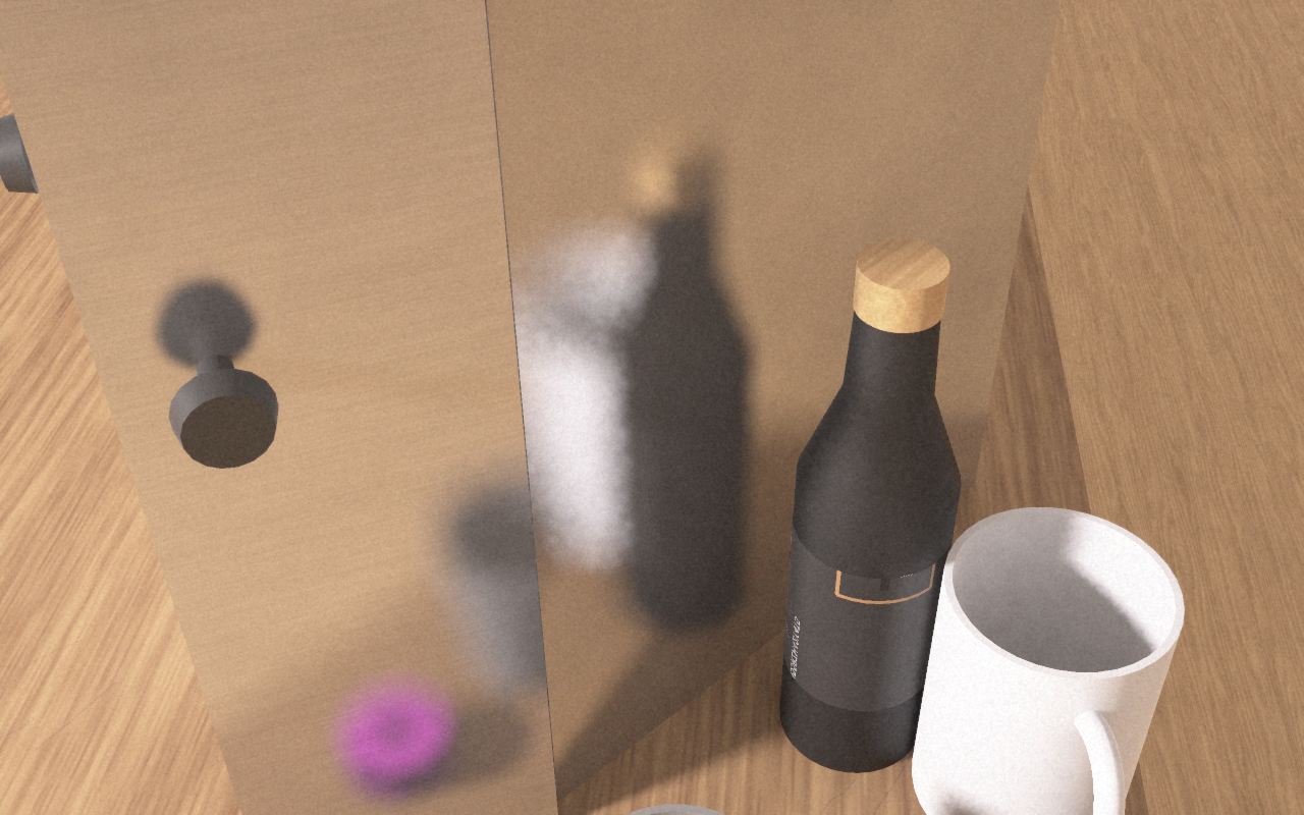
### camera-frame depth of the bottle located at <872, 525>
About 50.7cm.

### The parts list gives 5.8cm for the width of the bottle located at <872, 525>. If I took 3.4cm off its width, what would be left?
2.4cm.

